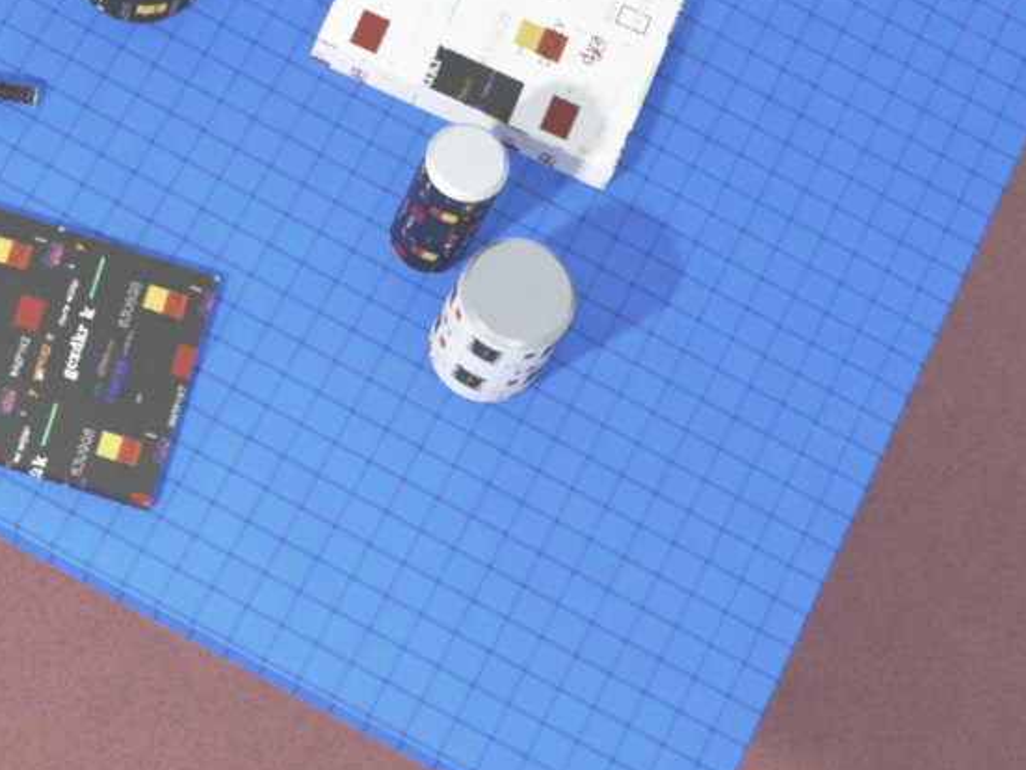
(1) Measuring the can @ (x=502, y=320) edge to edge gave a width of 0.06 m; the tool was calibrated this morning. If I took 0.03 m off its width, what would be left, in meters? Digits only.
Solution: 0.03
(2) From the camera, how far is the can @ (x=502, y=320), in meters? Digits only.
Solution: 1.74
